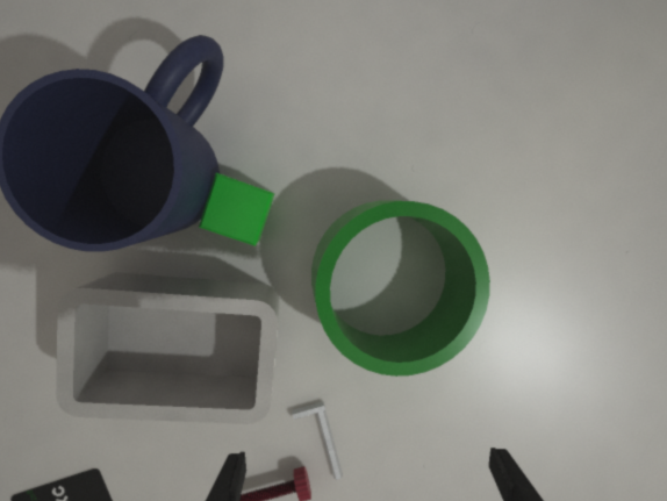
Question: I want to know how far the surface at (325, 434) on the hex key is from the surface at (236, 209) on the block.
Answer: It comes to 15 centimeters.

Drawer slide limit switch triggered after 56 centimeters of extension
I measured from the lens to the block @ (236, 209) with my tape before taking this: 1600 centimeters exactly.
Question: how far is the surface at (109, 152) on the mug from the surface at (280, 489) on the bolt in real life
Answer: It's about 22 centimeters.

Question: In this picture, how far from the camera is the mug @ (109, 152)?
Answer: Roughly 25.4 centimeters from the viewpoint.

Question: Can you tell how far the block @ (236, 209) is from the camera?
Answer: That 1600 centimeters doesn't fit this picture. I'd estimate 23.3 centimeters.

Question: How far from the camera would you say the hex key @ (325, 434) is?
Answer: Approximately 28.2 centimeters.

